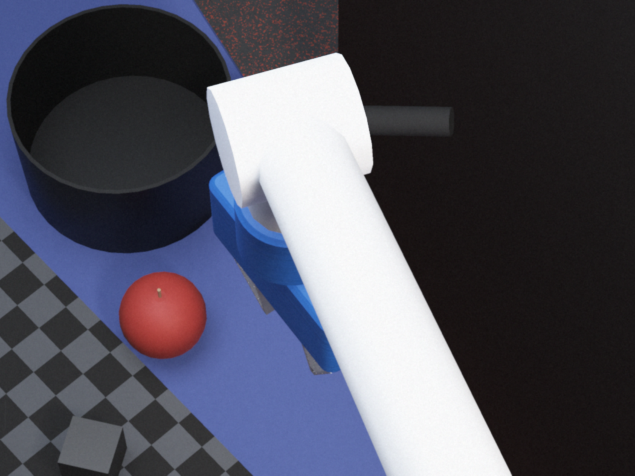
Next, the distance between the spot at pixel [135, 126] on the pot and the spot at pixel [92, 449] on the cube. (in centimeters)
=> 29.7 cm
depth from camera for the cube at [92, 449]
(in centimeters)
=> The cube at [92, 449] sits about 151.4 cm away.
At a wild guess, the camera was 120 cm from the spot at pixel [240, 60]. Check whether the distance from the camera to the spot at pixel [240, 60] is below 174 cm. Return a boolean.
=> false
